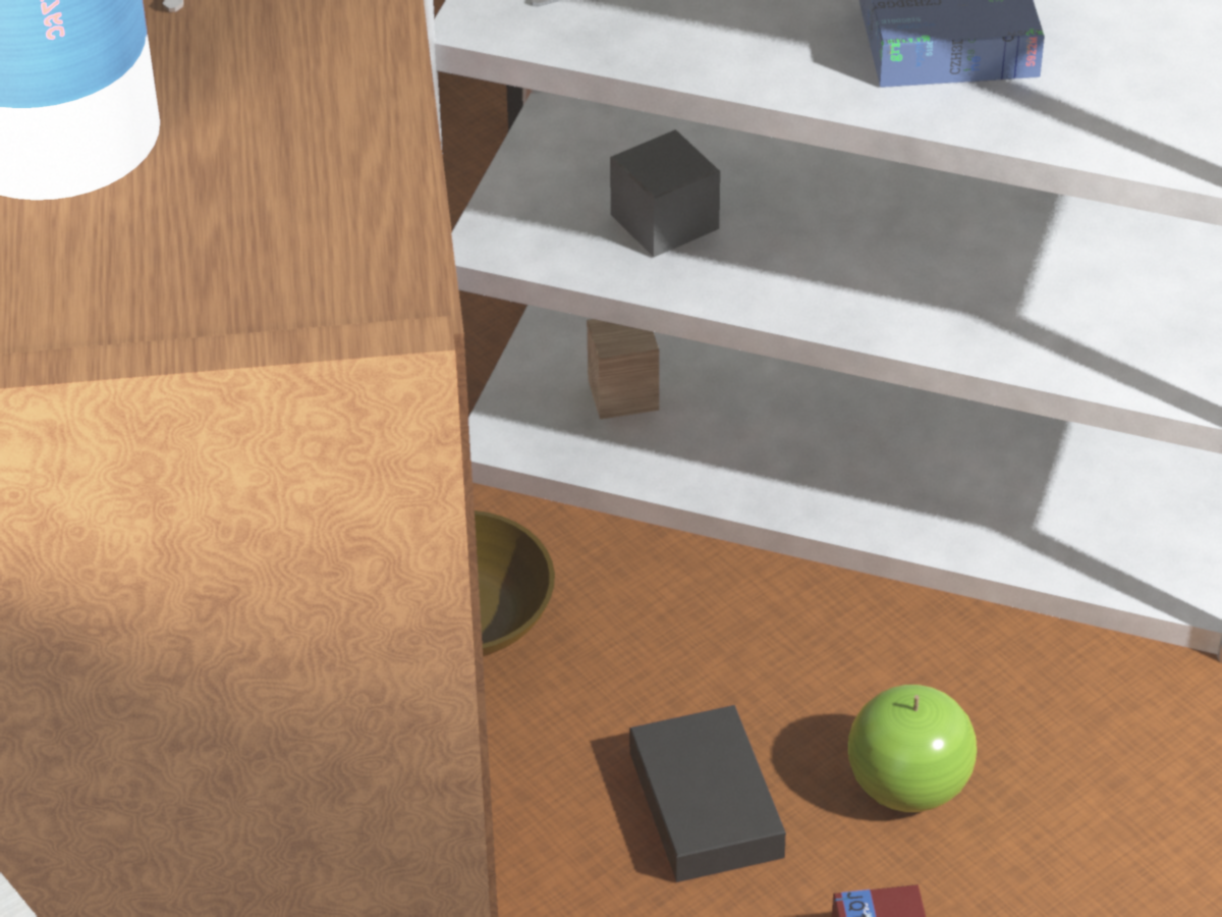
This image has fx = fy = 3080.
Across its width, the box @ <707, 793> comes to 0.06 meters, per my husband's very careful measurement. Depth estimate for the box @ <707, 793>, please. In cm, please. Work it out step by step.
Real span ≈ 6.0 cm (given)
Opposite edges: (652, 812), (761, 773)
Span in pixels = √((761 - 652)² + (812 - 773)²) = 116 px
Distance = focal length × real span / span in pixels = 3080 × 6.0 / 116 = 159.3 cm
